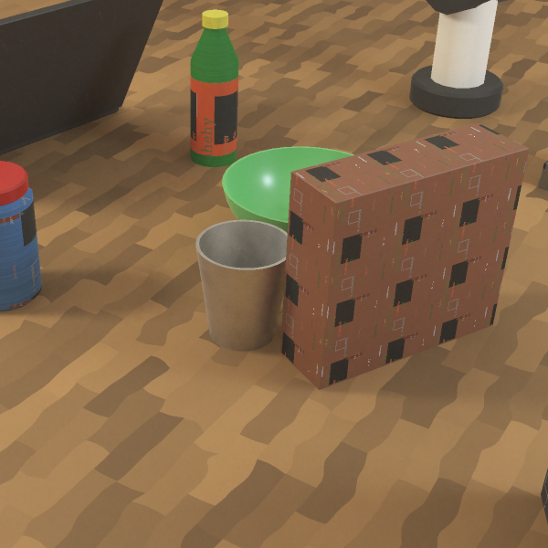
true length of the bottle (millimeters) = 185
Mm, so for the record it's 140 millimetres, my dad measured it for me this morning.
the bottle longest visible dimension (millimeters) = 140
